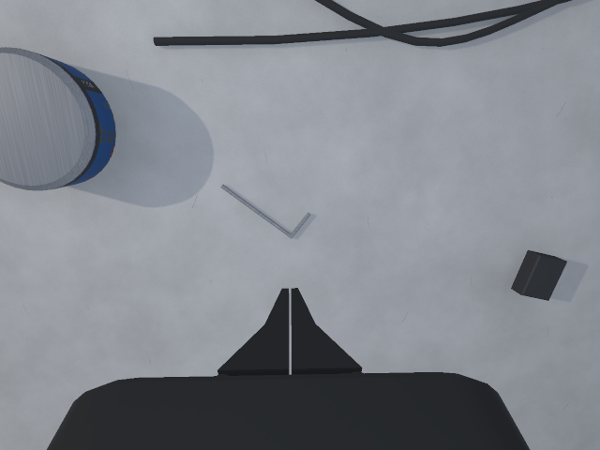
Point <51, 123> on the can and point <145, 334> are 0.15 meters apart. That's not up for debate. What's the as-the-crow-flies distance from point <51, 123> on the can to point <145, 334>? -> 0.15 meters
